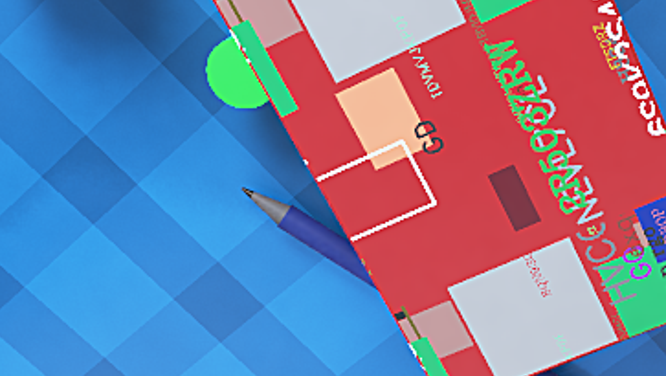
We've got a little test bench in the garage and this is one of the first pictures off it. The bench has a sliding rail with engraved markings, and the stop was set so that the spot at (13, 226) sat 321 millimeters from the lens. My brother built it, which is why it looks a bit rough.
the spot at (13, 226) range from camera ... 321 millimeters.
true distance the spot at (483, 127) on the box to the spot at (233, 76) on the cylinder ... 89 millimeters.
